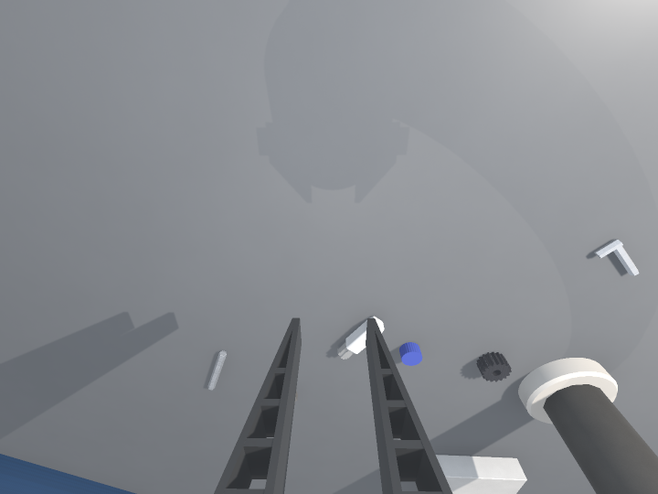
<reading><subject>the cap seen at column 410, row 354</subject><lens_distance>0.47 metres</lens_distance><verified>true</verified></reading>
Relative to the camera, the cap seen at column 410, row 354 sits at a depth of 0.47 metres.
